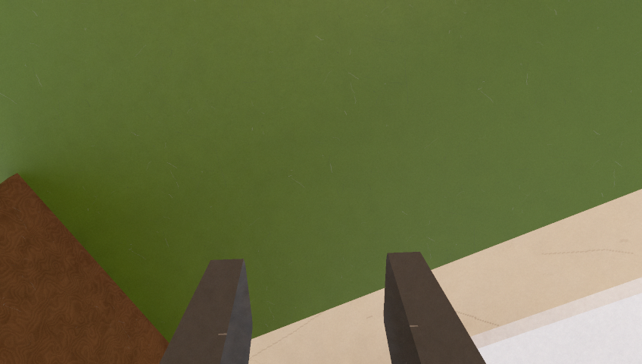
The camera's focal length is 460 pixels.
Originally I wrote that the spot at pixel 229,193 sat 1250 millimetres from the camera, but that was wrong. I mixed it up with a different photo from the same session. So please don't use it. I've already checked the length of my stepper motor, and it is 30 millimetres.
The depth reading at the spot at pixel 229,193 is 804 millimetres.
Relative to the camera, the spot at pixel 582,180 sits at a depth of 793 millimetres.
